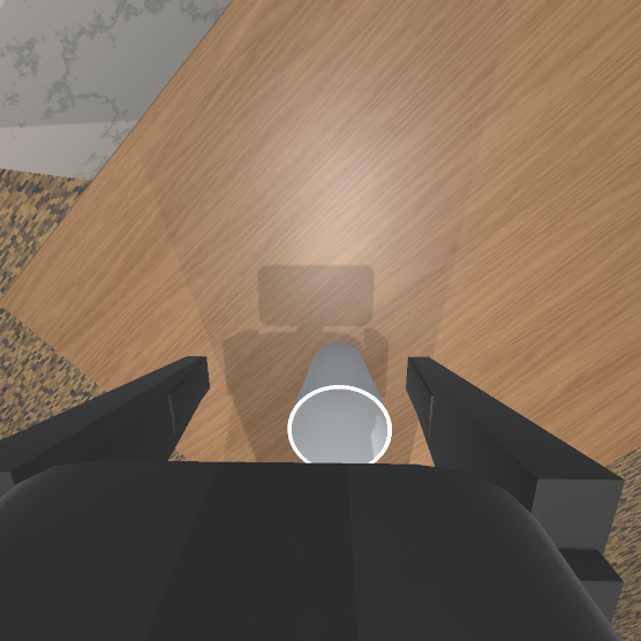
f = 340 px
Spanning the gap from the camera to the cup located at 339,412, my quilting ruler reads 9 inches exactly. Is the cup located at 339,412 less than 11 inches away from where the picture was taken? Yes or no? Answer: yes
